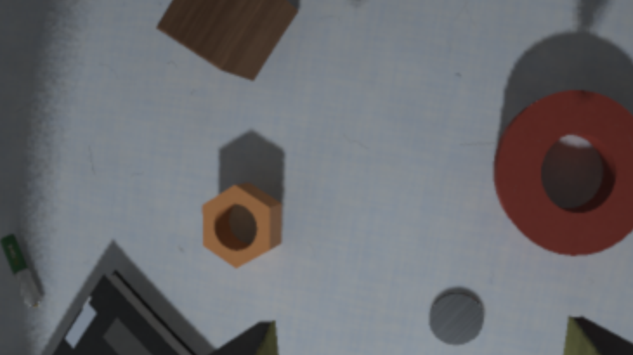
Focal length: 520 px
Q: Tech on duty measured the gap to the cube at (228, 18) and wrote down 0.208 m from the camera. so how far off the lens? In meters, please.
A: 0.208
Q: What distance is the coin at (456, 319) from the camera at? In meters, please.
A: 0.229
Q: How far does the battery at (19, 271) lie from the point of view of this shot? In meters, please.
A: 0.284
